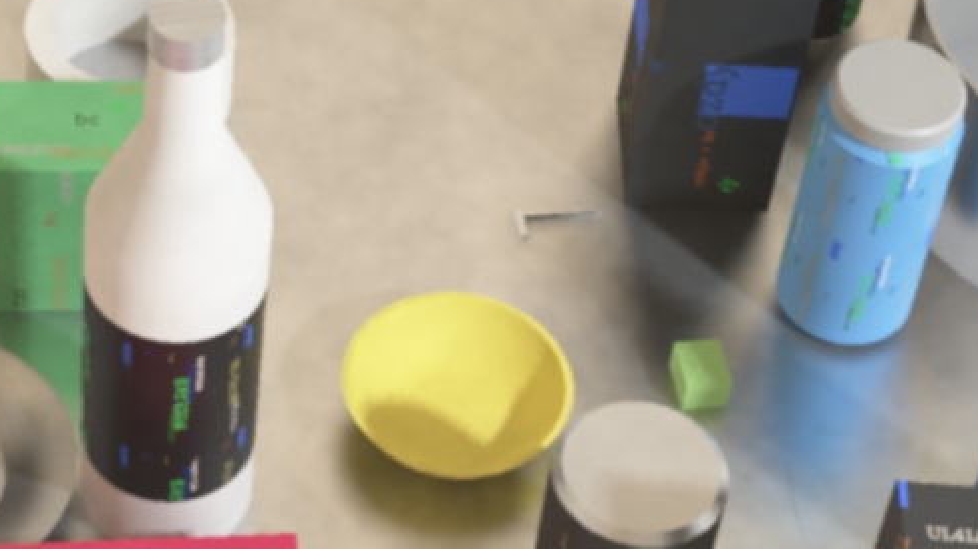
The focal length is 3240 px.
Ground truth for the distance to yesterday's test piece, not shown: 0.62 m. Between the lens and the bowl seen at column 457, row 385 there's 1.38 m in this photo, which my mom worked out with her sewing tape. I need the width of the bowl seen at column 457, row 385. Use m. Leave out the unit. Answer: 0.1
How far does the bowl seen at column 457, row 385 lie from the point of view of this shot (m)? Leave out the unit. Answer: 1.38
